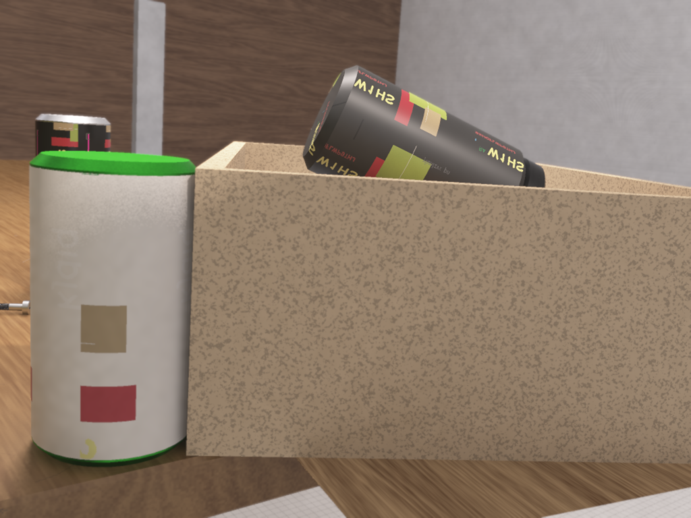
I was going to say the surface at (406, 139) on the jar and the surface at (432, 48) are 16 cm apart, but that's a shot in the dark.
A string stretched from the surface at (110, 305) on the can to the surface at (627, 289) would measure 21 cm.
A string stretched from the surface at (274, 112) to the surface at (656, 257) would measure 392 cm.
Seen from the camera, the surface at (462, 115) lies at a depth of 437 cm.
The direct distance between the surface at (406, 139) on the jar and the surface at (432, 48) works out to 426 cm.
